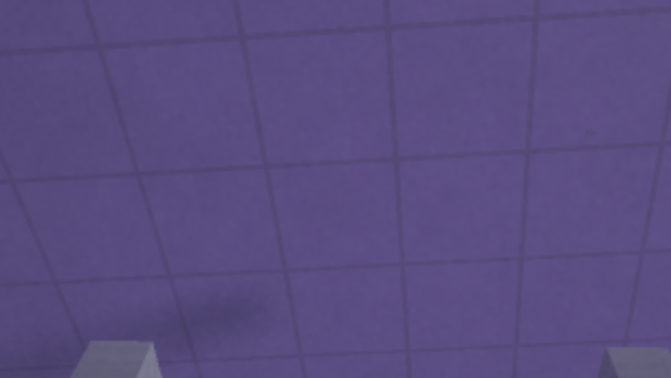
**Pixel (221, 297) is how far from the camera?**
~14.7 cm

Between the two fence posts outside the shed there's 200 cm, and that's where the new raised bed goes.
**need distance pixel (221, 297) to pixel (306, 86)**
~5.7 cm

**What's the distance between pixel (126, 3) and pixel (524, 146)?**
~7.9 cm

